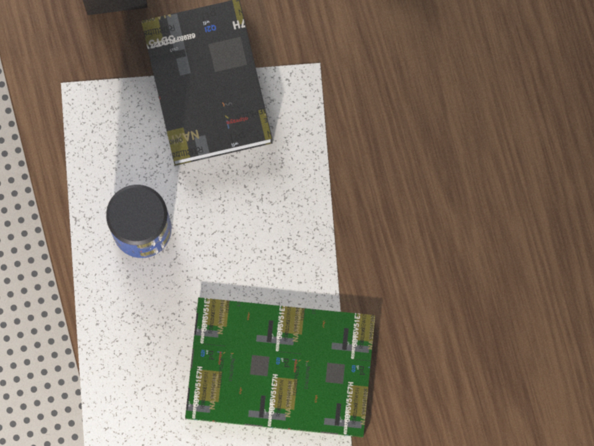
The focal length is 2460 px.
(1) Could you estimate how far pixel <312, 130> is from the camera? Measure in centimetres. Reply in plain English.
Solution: Pixel <312, 130> is at a depth of 308cm.
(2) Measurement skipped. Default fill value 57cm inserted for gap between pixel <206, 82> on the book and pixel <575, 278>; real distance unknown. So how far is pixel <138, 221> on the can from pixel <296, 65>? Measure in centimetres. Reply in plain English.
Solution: The direct distance between pixel <138, 221> on the can and pixel <296, 65> works out to 31cm.
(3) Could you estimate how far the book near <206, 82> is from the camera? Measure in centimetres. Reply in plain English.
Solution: The book near <206, 82> sits 306cm from the camera.
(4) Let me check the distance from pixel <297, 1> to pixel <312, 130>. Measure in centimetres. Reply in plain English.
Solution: Measured in 3D, the distance from pixel <297, 1> to pixel <312, 130> is 17cm.
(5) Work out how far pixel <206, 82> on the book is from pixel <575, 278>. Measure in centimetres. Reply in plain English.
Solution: The segment joining pixel <206, 82> on the book and pixel <575, 278> has a length of 52cm.
